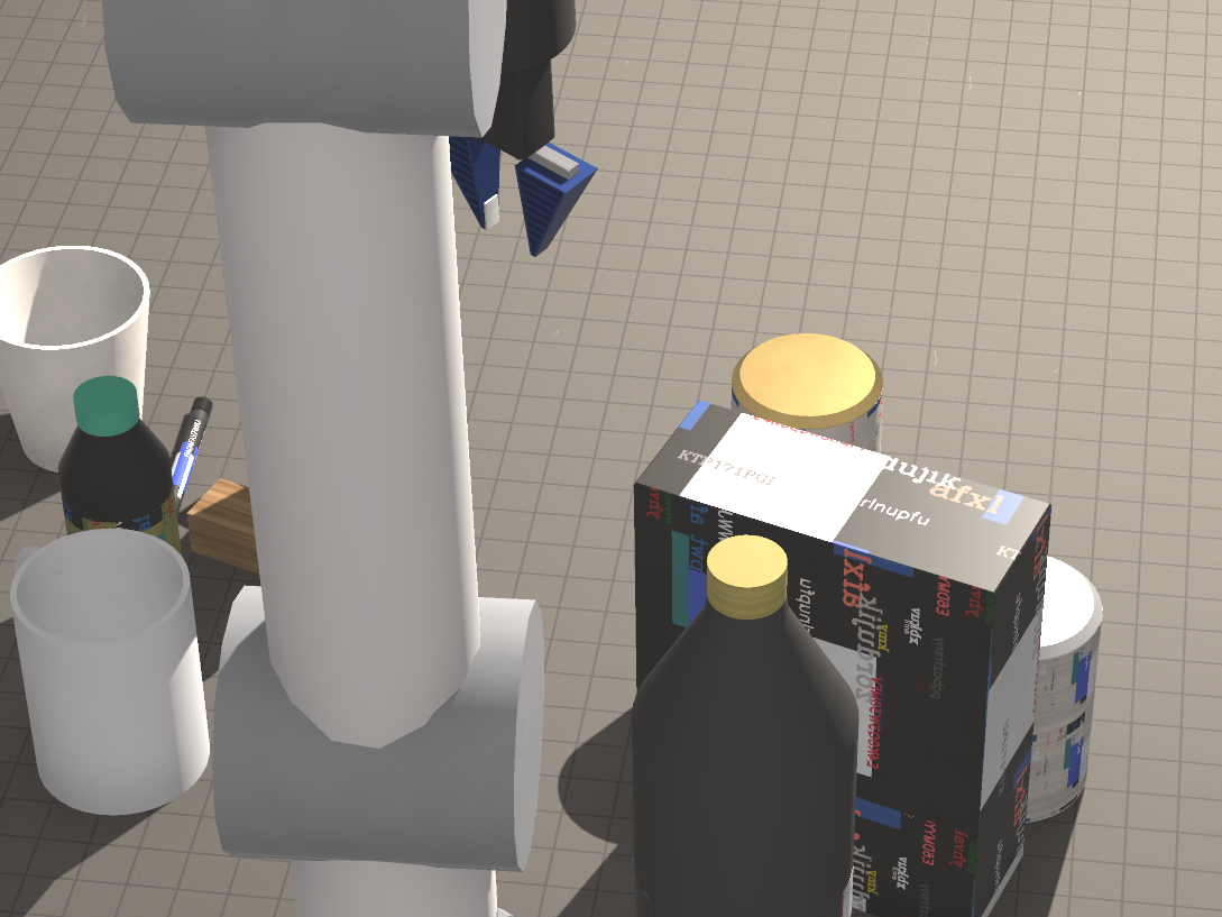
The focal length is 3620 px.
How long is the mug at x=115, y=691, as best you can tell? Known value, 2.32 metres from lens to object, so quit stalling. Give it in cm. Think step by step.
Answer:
Distance: about 232.0 cm, as given
Endpoints: (90, 530), (135, 812)
Size in the image = sqrt((135 - 90)^2 + (812 - 530)^2) = 286 px
Actual size = distance * size in the image / focal length = 232.0 * 286 / 3620 = 18.3 cm
